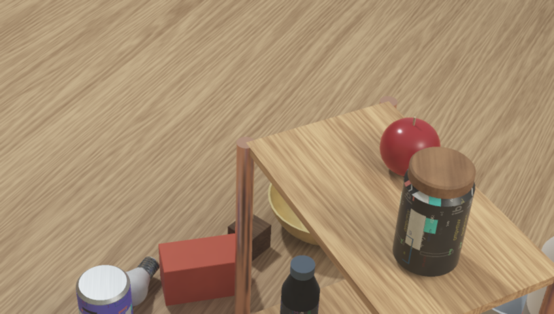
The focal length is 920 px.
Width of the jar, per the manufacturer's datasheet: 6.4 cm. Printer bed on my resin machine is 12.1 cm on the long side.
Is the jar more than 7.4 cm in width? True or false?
false
